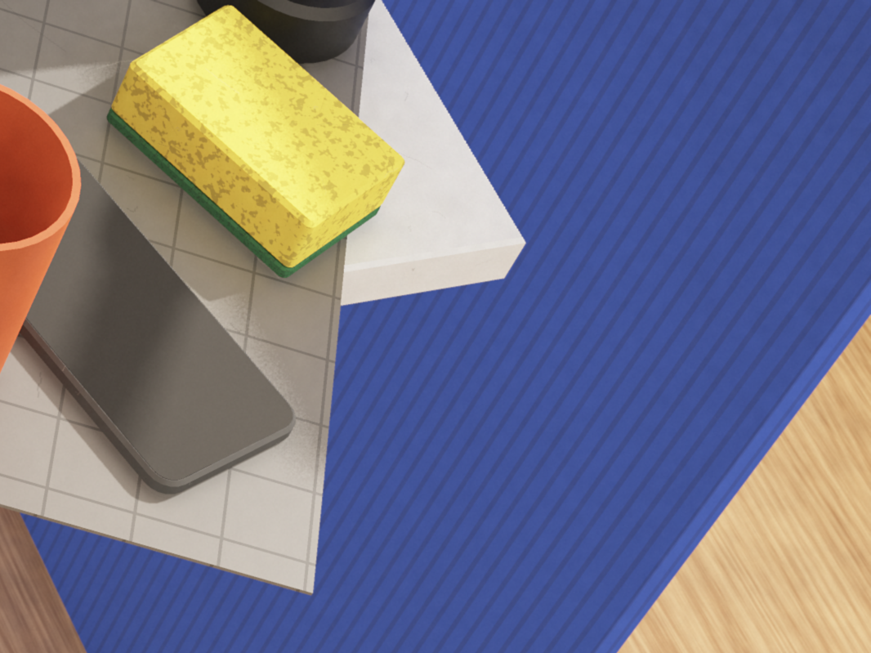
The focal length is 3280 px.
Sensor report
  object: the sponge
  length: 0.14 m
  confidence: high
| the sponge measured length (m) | 0.14 |
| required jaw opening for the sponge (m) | 0.09 |
